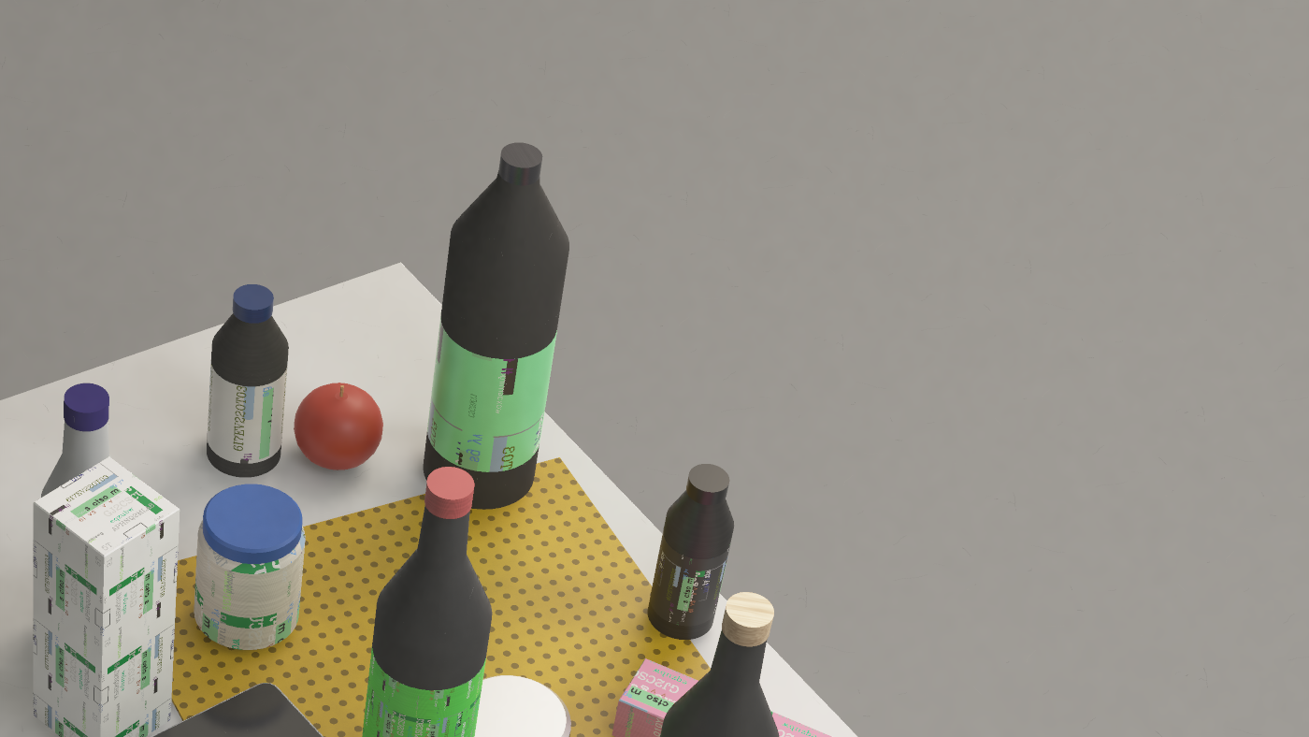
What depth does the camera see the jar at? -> approximately 203 centimetres
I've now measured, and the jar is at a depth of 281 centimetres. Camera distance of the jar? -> 281 centimetres
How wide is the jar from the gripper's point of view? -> approximately 10 centimetres
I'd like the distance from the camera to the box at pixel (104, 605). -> approximately 261 centimetres
